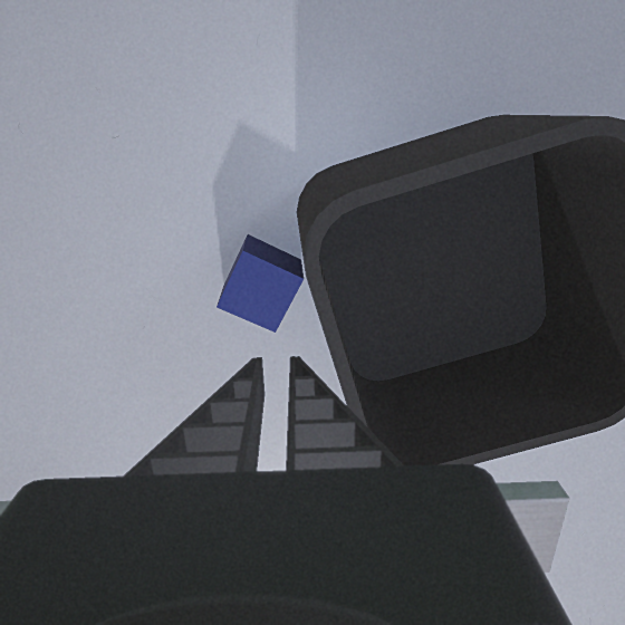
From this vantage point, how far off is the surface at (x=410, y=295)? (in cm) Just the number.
26
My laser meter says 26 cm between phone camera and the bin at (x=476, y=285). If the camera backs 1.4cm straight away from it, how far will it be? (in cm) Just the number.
27.4
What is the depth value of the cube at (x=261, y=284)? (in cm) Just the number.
22.1
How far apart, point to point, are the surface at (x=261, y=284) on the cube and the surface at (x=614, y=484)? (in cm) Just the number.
30.3
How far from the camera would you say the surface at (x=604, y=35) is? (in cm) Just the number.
21.6
